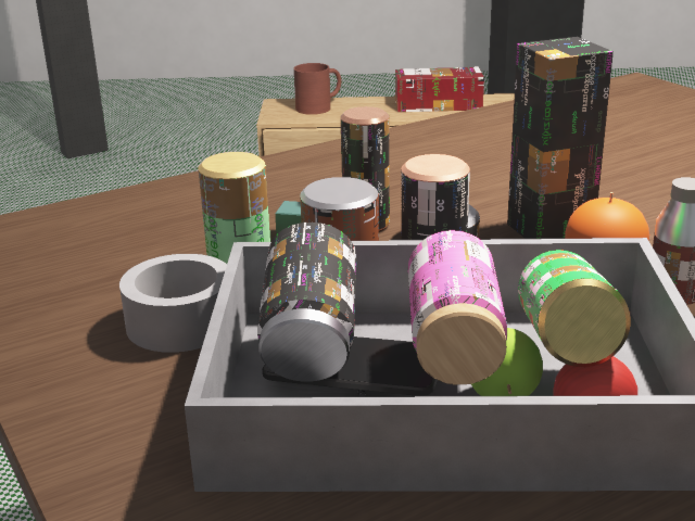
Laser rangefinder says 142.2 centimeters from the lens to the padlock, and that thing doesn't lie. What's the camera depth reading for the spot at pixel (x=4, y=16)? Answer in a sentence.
I'd estimate 390.5 centimeters.
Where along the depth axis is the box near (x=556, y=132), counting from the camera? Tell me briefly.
Around 97.8 centimeters.
